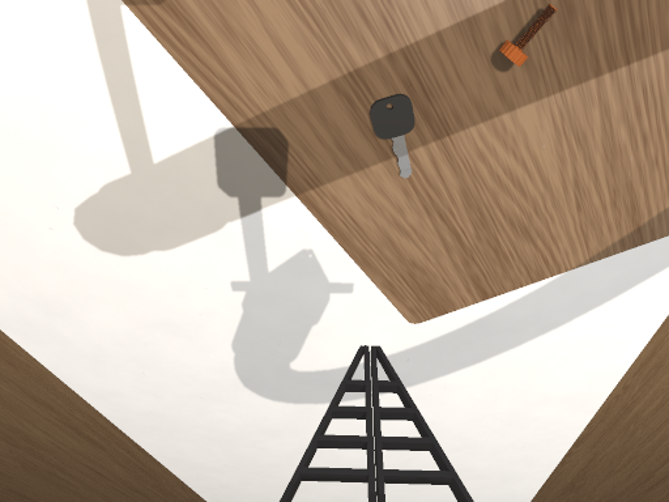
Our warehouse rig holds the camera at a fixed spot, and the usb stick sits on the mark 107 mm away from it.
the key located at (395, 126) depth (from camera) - 239 mm
